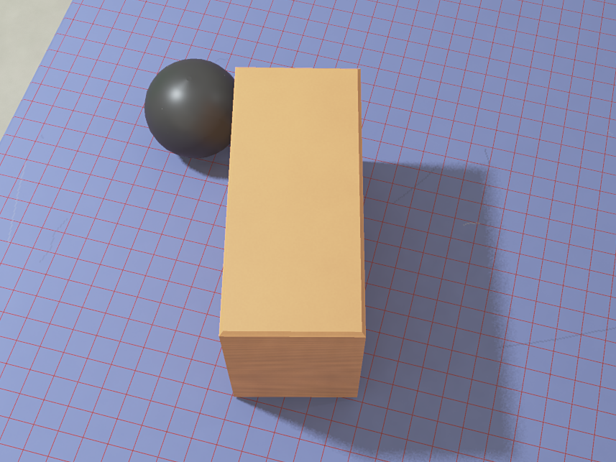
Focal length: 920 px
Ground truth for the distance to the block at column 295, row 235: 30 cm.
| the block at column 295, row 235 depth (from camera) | 30 cm |
